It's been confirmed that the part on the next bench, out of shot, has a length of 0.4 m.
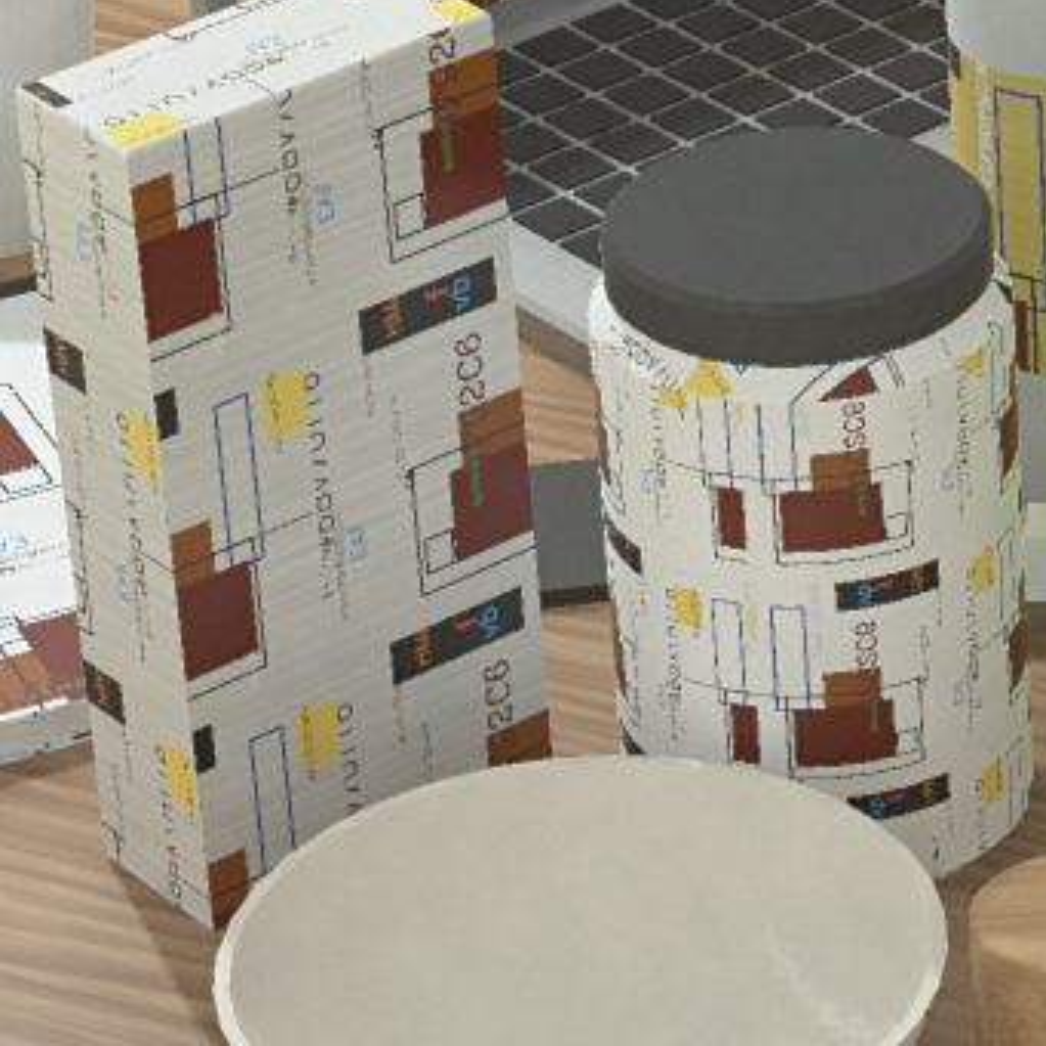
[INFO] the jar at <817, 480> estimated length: 0.14 m
